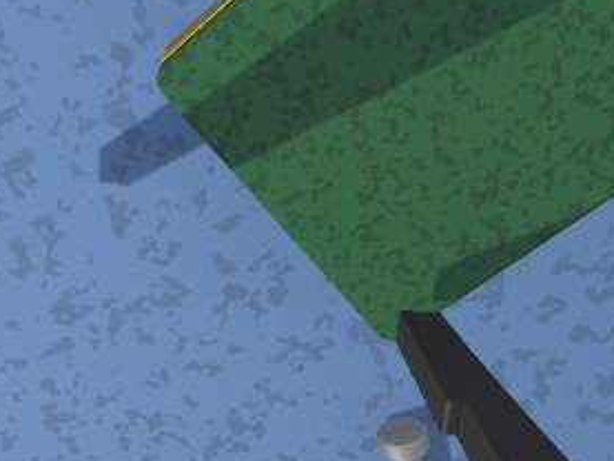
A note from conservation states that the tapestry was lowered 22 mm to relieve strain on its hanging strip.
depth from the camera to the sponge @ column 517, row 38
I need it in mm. 137
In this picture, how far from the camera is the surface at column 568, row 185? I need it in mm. 148
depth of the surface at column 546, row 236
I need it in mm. 152
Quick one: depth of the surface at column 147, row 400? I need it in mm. 185
